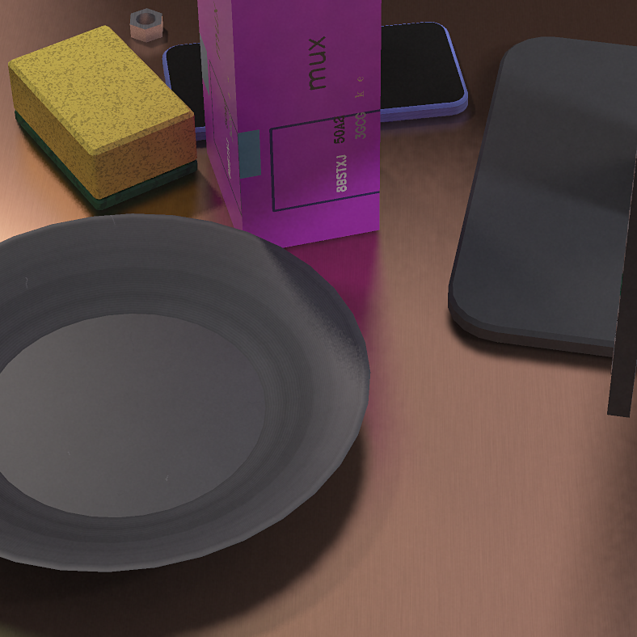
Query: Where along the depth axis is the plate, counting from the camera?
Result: about 92.5 cm
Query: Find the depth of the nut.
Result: about 110.7 cm
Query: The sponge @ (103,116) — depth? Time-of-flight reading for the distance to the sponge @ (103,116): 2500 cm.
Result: 2500 cm can't be right. It looks like about 100.9 cm.
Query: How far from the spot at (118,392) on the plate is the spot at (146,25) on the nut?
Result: about 25.7 cm
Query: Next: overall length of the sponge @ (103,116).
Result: about 9.2 cm
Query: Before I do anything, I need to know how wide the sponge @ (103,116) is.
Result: about 6.4 cm
